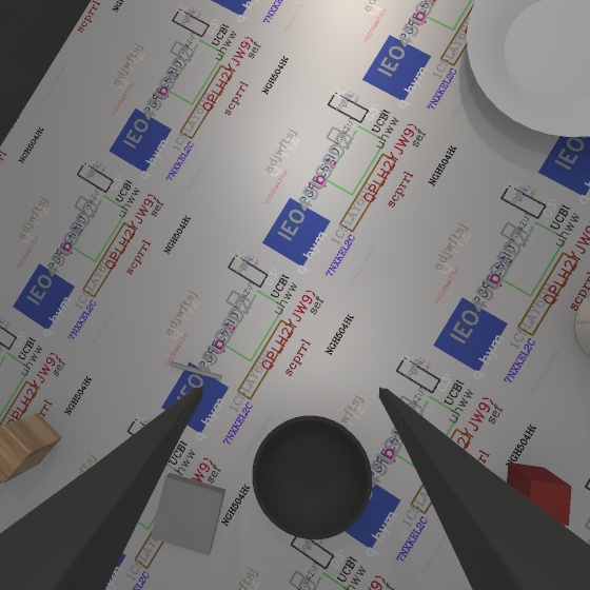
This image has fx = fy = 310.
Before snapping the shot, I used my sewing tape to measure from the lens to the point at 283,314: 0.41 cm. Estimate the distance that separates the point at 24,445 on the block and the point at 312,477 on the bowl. Roughly 22 cm.
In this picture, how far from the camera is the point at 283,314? It looks closer to 25.8 cm, so I'd double-check that 0.41 cm.
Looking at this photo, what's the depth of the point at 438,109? Looks like 25.7 cm.
